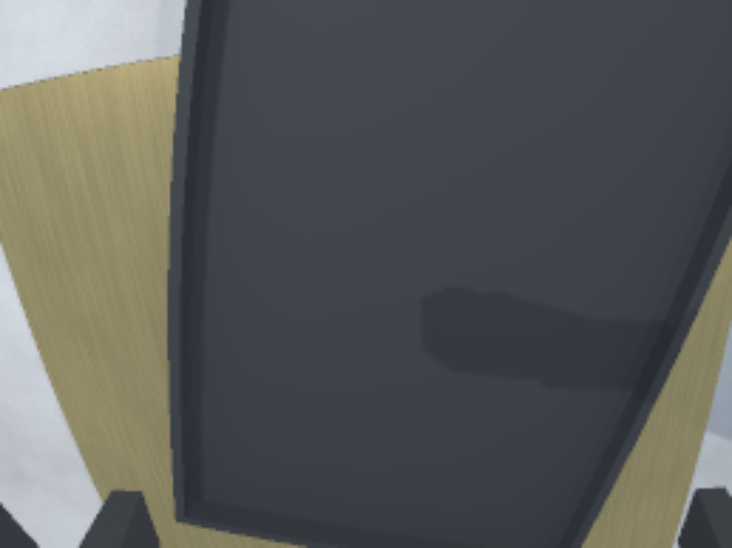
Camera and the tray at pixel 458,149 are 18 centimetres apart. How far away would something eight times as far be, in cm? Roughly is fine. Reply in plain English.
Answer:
It works out to 144 centimetres.
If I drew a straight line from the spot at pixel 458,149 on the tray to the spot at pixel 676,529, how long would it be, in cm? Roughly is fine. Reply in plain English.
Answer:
Straight line: 17 centimetres.
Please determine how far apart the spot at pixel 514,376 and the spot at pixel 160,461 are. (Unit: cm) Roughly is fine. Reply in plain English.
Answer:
It comes to 13 centimetres.
